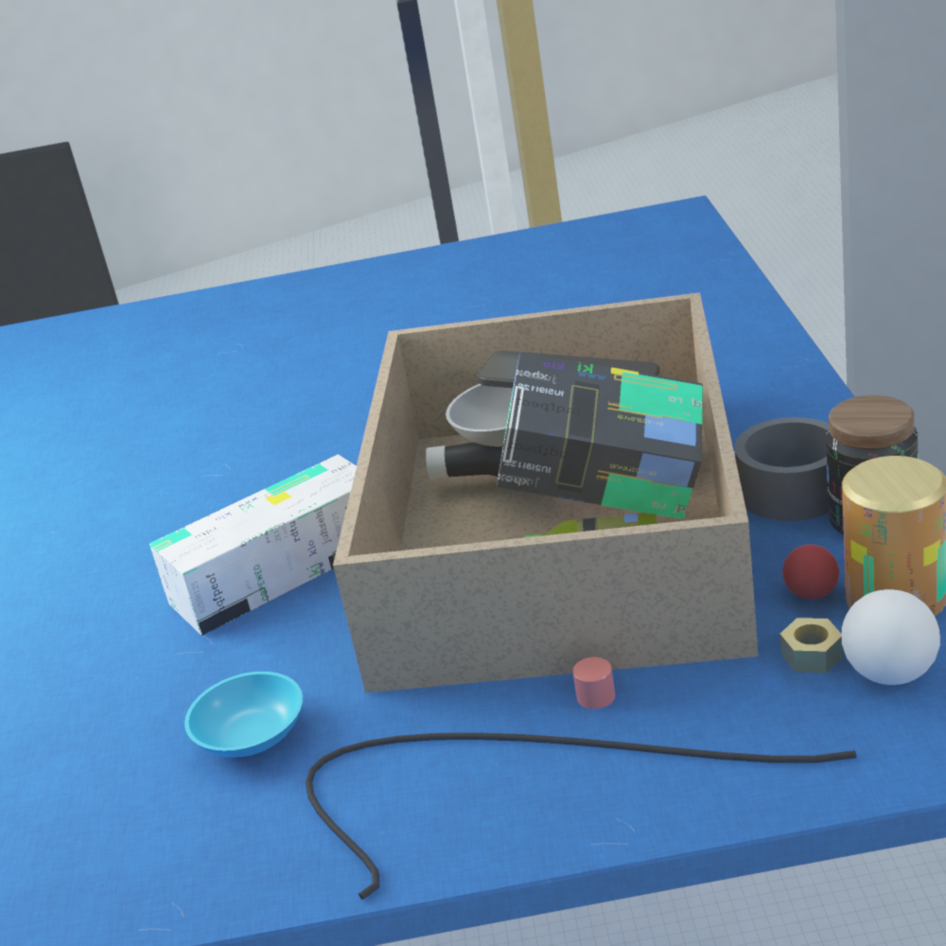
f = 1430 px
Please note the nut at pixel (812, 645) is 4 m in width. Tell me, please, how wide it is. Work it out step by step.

4 m can't be right, so I'll go by the picture.
Depth ~ 104.0 cm
Endpoints: (780, 644), (841, 646)
Size in pixels = sqrt((841 - 780)**2 + (646 - 644)**2) = 61 px
Real size = depth * size in pixels / focal length = 104.0 * 61 / 1430 = 4.4 cm
